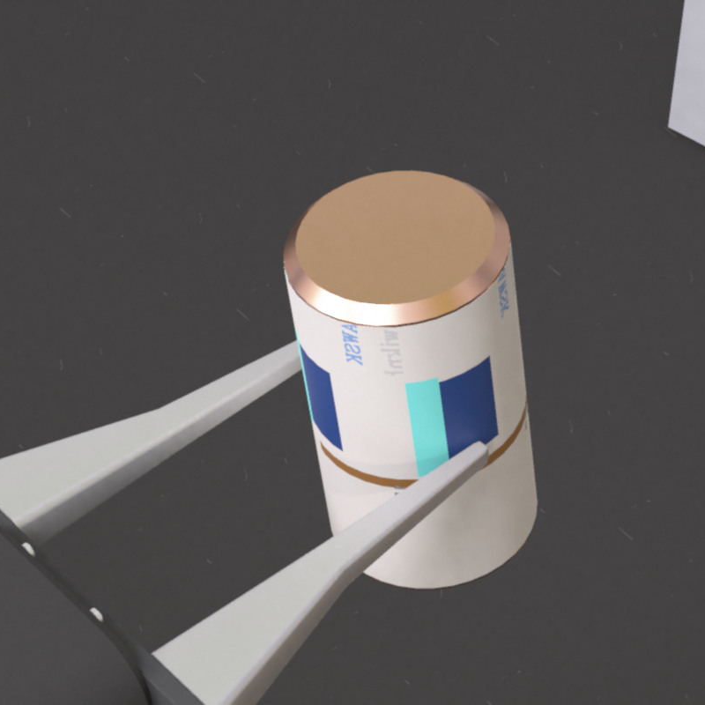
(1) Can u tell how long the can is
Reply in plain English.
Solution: About 132 mm, I think.
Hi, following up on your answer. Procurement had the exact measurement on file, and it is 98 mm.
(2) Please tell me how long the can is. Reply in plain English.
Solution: 98 mm.
